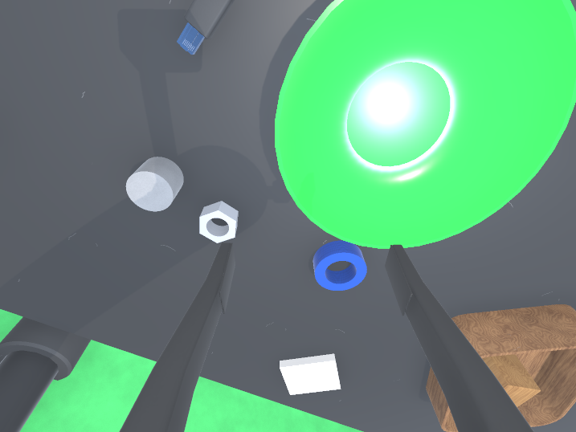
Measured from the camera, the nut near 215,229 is 0.28 m away.
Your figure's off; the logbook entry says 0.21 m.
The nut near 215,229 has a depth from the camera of 0.21 m.
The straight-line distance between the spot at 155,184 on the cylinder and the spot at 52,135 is 0.07 m.
